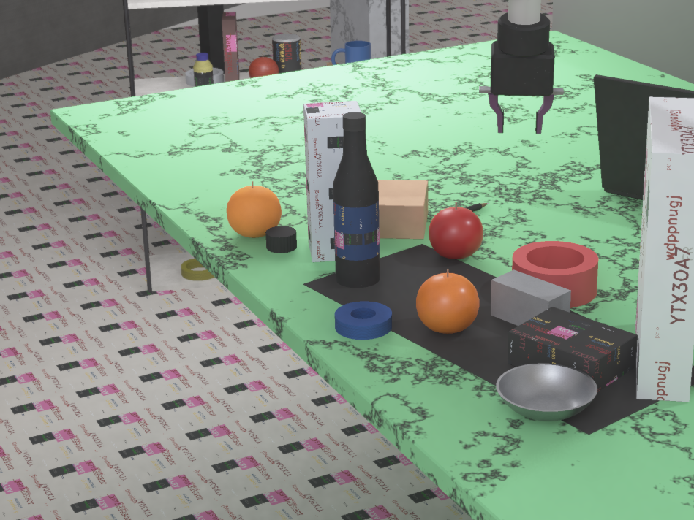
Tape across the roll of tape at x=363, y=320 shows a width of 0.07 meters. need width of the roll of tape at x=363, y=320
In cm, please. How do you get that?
Physical size = 7.0 cm (from the question)
No estimate is needed, so the answer is 7.0 cm.
